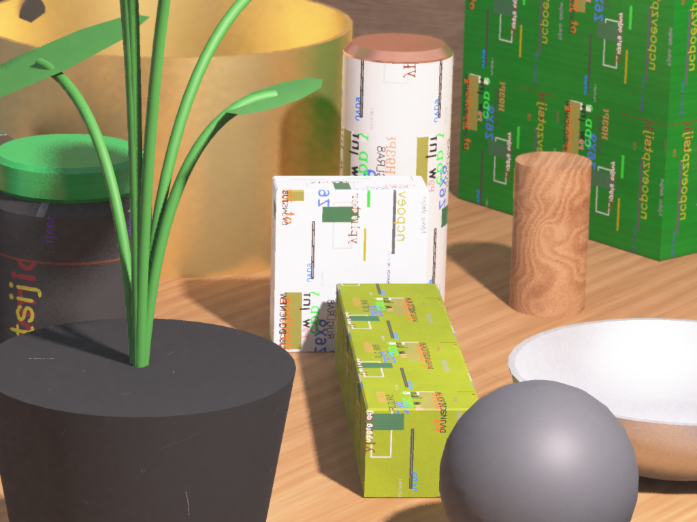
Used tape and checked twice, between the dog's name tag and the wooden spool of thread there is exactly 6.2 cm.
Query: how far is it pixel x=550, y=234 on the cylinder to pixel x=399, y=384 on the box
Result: 23.5 cm
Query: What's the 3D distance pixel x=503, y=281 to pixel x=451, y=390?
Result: 29.3 cm
